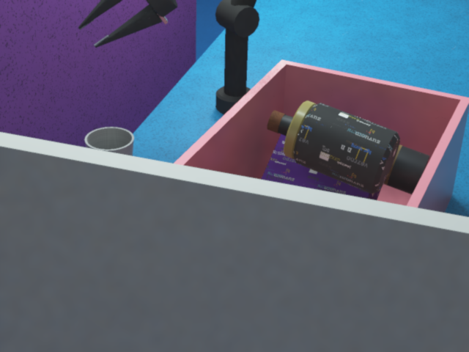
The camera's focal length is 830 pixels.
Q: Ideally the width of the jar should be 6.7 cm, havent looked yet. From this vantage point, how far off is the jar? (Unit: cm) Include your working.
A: Actual size ≈ 8.7 cm
Opposite edges: (328, 176), (352, 115)
Size in pixels = √((352 - 328)² + (176 - 115)²) = 66 px
Depth = focal length × actual size / size in pixels = 830 × 8.7 / 66 = 109.4 cm
